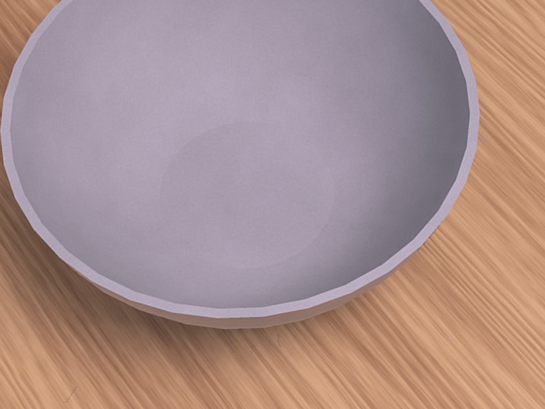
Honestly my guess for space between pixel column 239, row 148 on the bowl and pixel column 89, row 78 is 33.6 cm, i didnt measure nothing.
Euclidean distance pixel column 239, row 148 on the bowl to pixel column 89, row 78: 5.7 cm
